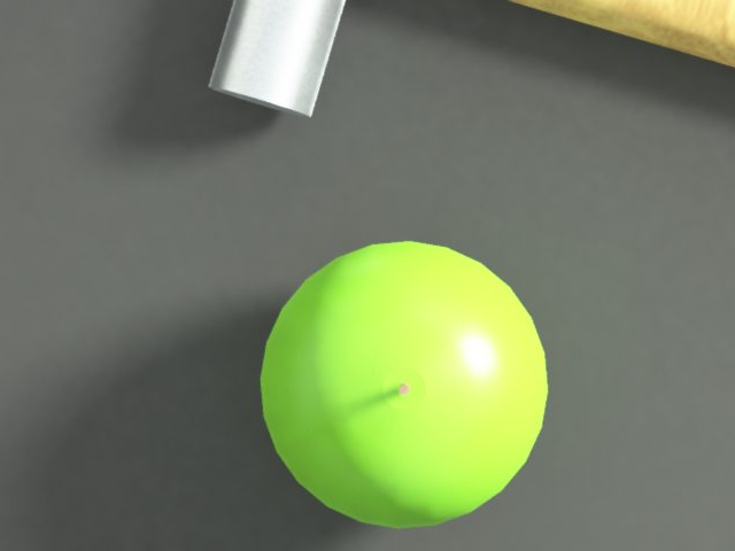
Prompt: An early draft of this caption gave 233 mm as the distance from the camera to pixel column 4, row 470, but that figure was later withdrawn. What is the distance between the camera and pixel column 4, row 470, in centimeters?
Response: About 77.3 cm.

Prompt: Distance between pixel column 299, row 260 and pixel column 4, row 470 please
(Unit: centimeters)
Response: About 9.3 cm.

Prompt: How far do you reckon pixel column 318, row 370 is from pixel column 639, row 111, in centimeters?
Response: About 12 cm.

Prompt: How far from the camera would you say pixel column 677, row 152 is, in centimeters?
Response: About 77.2 cm.

